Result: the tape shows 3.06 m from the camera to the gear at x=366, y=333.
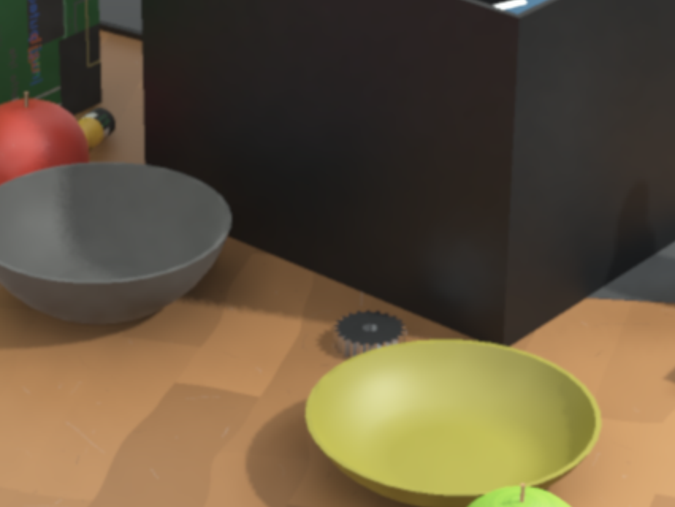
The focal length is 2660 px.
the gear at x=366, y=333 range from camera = 3.06 m.
